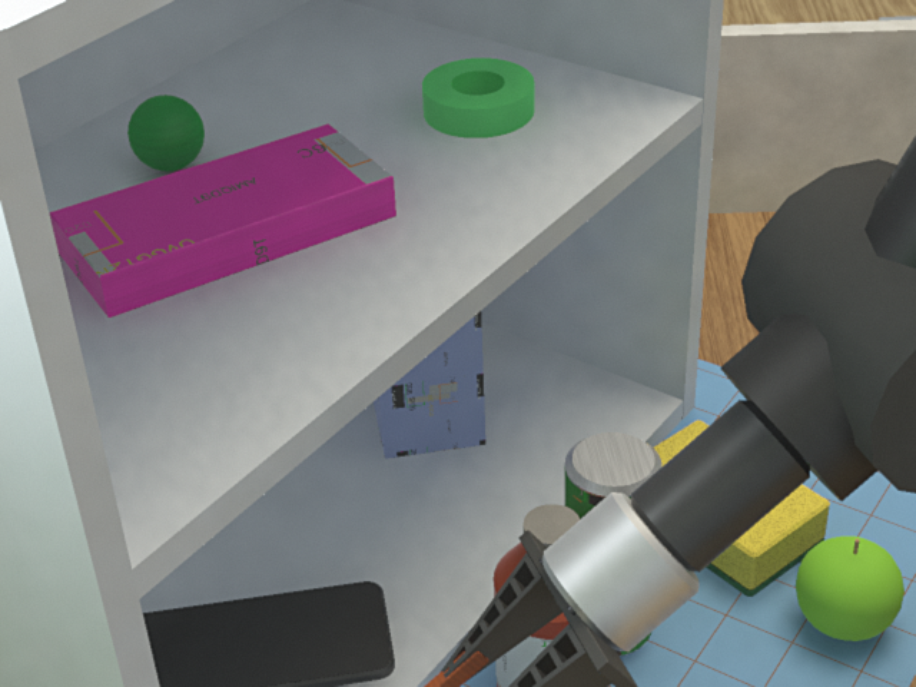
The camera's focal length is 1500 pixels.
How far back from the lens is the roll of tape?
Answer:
About 34.4 inches
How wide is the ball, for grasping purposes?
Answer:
About 1.6 inches
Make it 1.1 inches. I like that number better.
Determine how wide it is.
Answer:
About 1.6 inches
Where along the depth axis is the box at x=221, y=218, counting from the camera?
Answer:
About 30.1 inches
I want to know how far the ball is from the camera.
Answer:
About 32.6 inches
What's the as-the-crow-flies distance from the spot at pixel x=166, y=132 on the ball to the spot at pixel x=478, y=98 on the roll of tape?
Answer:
About 7.1 inches
